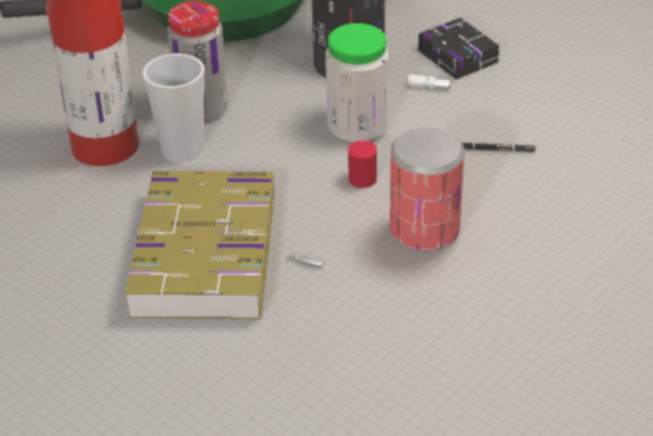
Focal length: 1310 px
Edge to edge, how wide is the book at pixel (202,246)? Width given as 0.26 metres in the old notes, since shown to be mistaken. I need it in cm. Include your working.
Distance ≈ 130.4 cm
Opposite edges: (137, 244), (269, 245)
Size in pixels = √((269 - 137)² + (245 - 244)²) = 132 px
True size = distance · size in pixels / focal length = 130.4 · 132 / 1310 = 13.1 cm
